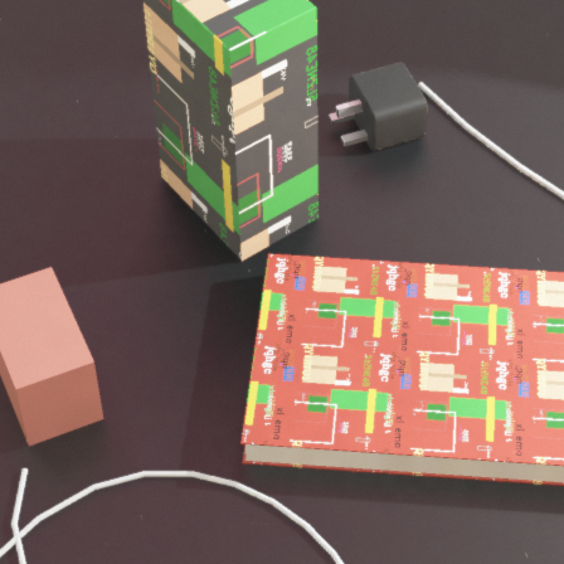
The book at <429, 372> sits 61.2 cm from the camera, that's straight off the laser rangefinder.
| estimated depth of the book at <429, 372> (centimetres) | 61.2 |
